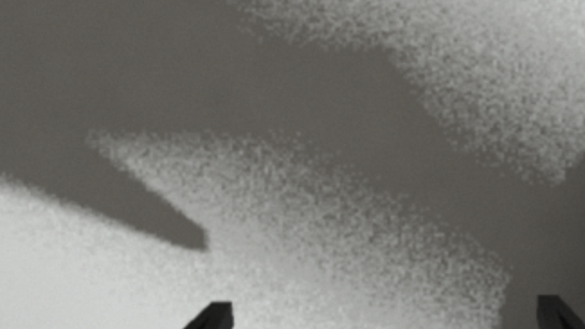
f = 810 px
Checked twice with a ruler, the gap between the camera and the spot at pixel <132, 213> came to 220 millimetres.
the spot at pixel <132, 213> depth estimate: 220 millimetres.
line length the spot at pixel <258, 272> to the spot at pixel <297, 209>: 22 millimetres.
